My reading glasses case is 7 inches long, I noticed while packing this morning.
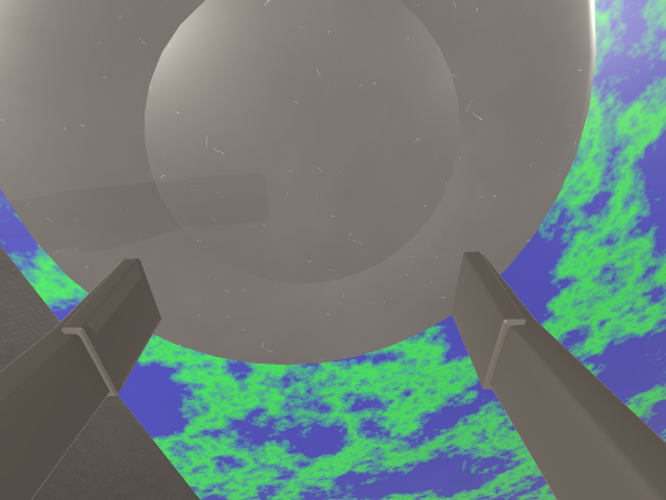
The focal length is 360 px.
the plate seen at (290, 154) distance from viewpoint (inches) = 6.6
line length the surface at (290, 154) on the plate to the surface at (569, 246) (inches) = 7.4
